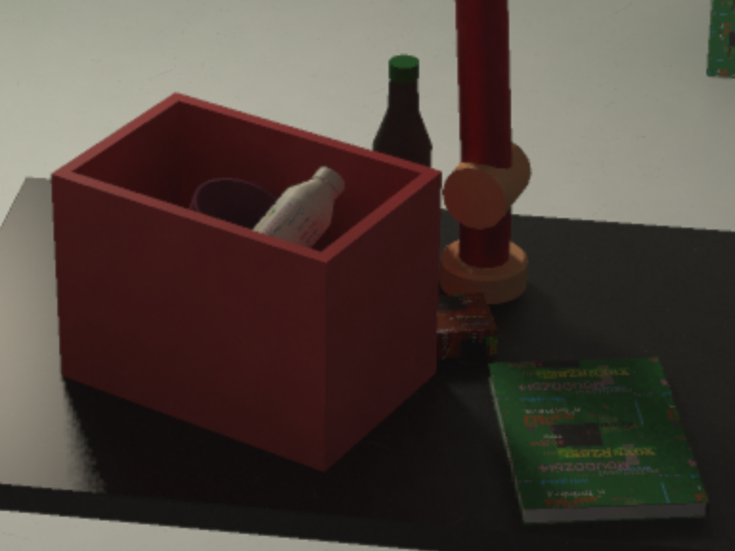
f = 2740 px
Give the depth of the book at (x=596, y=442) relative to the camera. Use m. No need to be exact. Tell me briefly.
The depth is 2.5 metres.
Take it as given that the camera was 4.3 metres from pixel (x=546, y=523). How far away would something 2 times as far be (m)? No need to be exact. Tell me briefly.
Going by the figure you gave, it's 8.6 metres.
